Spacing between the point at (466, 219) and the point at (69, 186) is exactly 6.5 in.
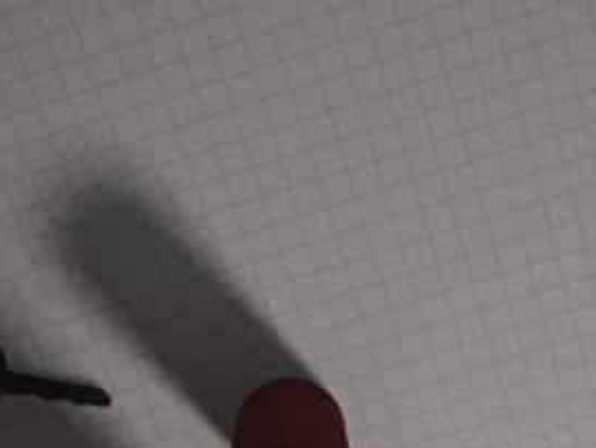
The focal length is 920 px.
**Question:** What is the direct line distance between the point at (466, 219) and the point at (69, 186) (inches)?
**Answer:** 6.5 in

